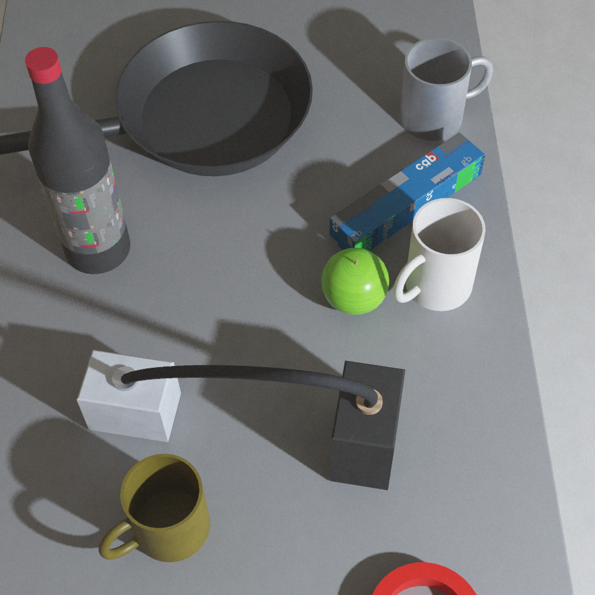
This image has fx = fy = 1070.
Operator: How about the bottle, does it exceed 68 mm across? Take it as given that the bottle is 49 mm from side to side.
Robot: No
